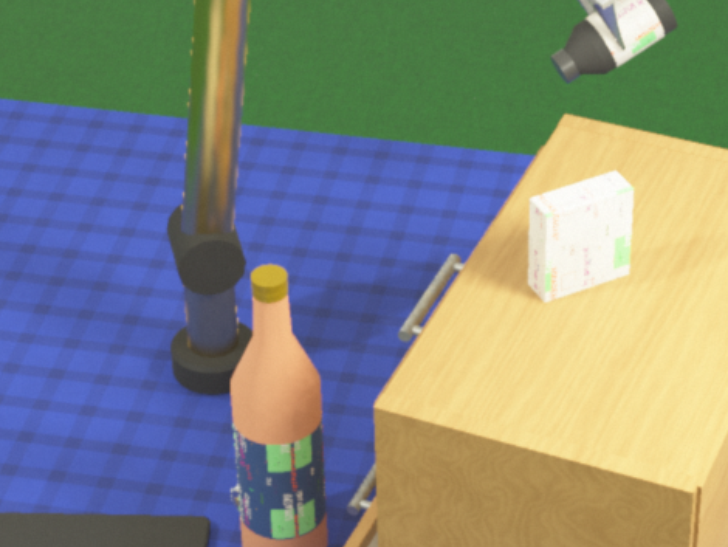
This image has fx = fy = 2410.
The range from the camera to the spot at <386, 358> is 7.7 feet.
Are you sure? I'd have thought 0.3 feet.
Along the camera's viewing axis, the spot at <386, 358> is 7.7 feet out.
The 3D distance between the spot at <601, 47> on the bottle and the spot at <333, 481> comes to 1.5 feet.
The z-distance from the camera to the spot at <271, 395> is 6.6 feet.
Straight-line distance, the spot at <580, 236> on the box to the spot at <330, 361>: 1.8 feet.
